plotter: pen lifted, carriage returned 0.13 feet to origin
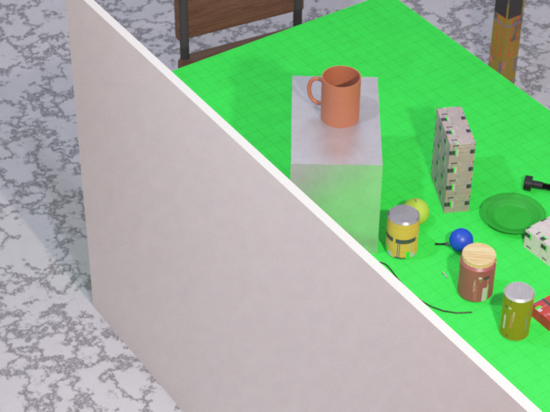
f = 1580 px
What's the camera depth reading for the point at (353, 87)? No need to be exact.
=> 12 feet, roughly.
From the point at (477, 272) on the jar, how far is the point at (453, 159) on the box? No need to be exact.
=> I'd say 1 foot.
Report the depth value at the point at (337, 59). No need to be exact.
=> Depth: 14 feet.
